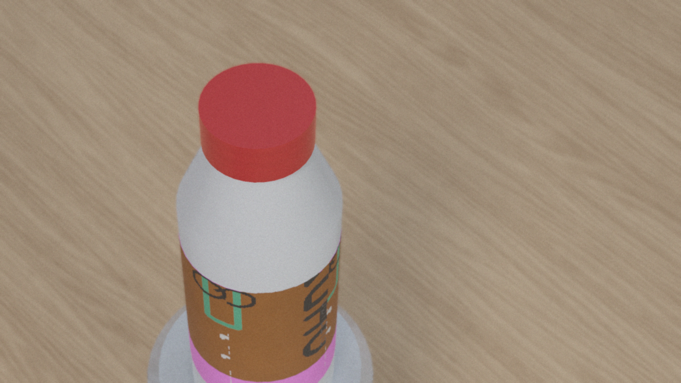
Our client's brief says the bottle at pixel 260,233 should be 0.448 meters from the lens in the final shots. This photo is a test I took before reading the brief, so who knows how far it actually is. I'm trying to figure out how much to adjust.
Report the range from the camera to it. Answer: Approx. 0.35 meters
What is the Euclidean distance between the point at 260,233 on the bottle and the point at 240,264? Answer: Approx. 0.011 meters
